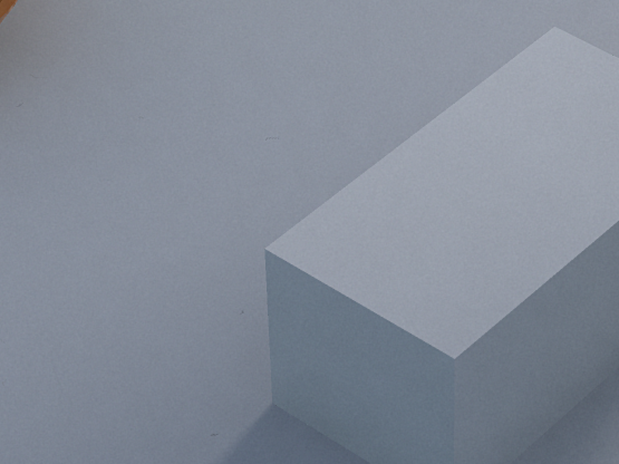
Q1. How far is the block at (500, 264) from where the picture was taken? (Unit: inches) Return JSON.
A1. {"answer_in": 22.2}

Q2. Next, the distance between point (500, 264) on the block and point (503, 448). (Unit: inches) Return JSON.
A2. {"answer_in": 1.5}

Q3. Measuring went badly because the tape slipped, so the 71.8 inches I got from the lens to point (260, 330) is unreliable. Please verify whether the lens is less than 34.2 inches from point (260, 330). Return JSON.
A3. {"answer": true}

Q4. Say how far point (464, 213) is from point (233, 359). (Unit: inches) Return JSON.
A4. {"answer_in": 2.5}

